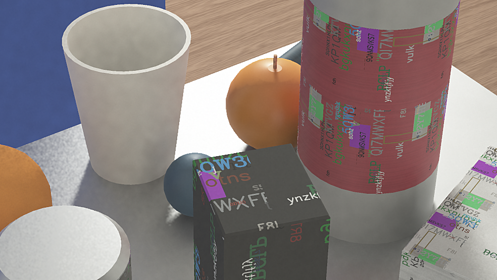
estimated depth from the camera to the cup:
72.6 cm.
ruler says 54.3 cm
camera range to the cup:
54.3 cm.
